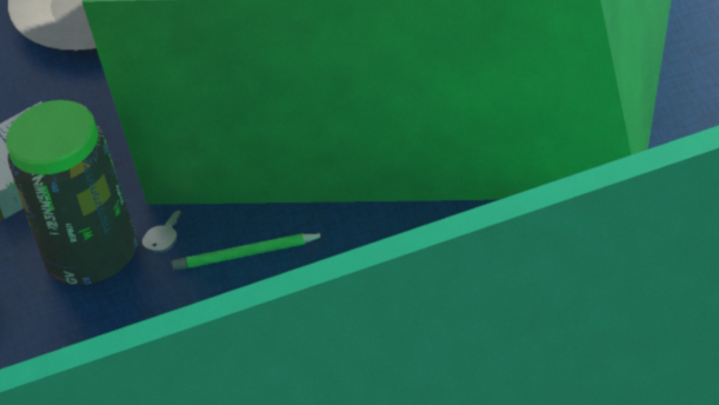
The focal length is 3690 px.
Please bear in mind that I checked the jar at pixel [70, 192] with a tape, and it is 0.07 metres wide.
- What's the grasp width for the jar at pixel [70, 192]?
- 0.07 metres wide.
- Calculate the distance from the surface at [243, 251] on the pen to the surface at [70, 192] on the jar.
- I get 0.14 metres.
